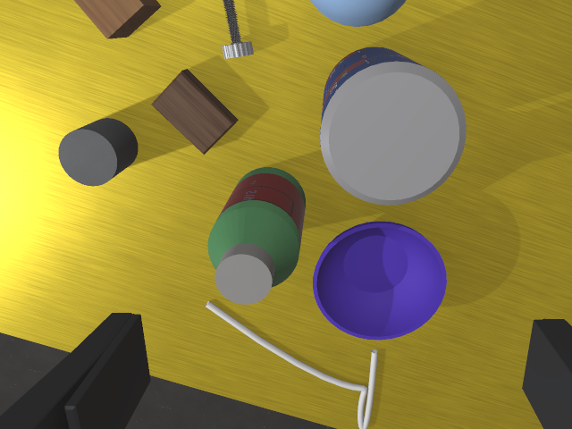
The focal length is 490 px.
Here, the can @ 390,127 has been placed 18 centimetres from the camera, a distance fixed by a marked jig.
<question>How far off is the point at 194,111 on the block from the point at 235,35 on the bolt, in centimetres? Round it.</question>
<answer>5</answer>
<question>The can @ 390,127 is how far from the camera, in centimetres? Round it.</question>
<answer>18</answer>
